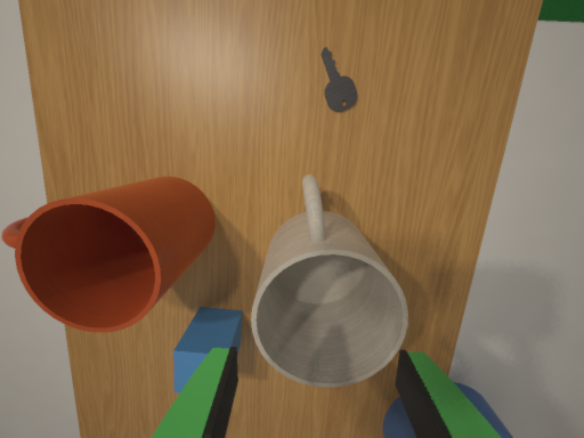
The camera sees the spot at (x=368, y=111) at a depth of 9 inches.
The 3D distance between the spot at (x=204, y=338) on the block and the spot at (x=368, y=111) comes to 8.9 inches.
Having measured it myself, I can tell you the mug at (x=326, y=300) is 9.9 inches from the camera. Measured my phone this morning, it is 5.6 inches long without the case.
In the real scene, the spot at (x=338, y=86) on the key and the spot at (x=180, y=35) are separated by 4.7 inches, point to point.
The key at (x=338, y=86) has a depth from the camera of 8.2 inches.
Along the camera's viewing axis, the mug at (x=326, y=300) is 9.9 inches out.
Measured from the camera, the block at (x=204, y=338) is 8.6 inches away.
